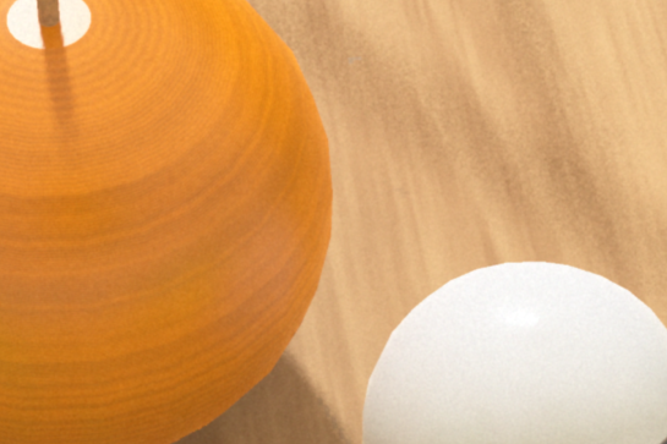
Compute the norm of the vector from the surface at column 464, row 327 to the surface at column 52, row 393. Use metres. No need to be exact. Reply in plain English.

A string stretched from the surface at column 464, row 327 to the surface at column 52, row 393 would measure 0.05 m.

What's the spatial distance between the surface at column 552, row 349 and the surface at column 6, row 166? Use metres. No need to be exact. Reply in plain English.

The distance from the surface at column 552, row 349 to the surface at column 6, row 166 is 0.06 m.

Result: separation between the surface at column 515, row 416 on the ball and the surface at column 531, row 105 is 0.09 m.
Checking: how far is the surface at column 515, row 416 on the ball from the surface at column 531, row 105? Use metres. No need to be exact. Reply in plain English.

The surface at column 515, row 416 on the ball and the surface at column 531, row 105 are 0.09 m apart.

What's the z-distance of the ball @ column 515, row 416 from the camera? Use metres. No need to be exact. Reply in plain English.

Measured from the camera, the ball @ column 515, row 416 is 0.32 m away.

